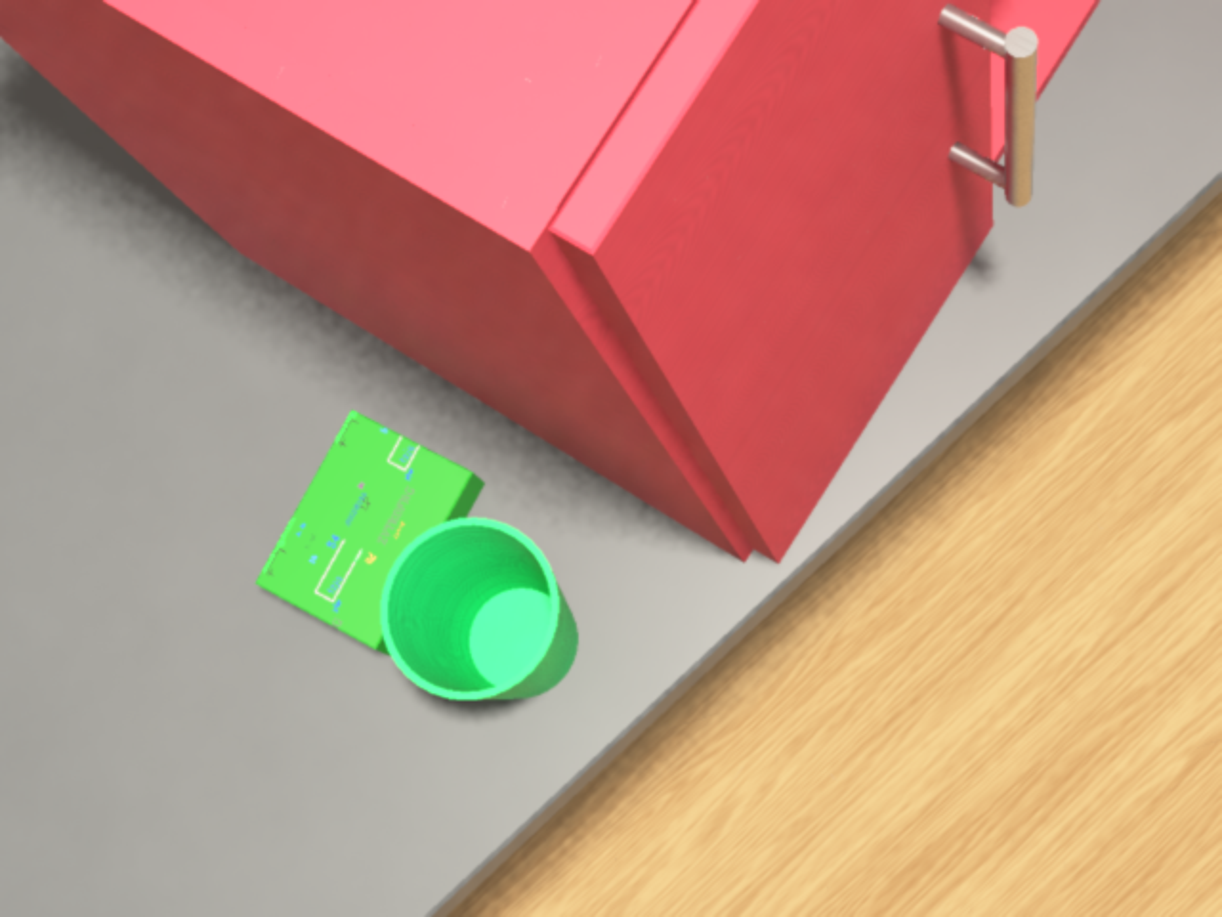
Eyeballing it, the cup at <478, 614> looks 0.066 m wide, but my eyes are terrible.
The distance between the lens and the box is 1.027 m.
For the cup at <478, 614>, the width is 0.082 m.
